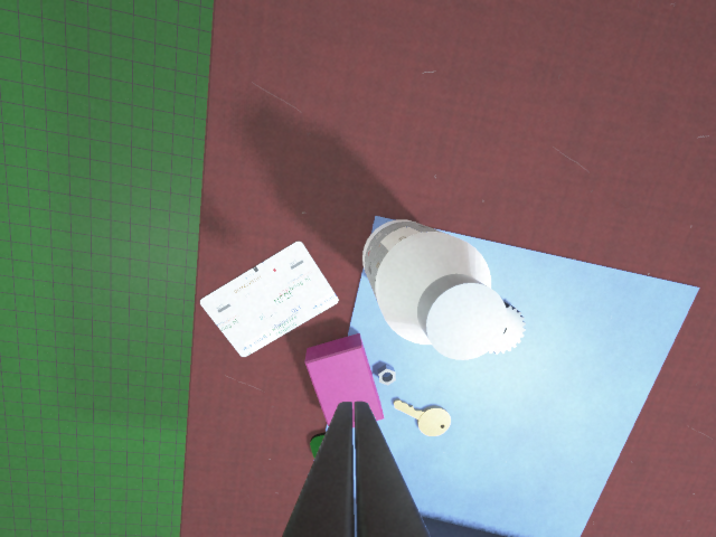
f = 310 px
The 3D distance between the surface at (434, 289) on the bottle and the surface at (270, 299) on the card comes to 145 mm.
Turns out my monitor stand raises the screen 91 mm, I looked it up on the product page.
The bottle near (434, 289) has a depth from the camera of 117 mm.
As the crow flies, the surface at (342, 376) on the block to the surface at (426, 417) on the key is 90 mm.
